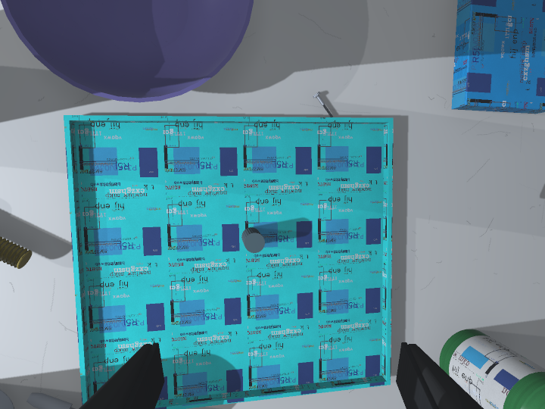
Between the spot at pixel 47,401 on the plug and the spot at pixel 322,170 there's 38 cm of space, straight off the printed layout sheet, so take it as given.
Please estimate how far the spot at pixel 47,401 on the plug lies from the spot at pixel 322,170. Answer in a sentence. I get 38 cm.
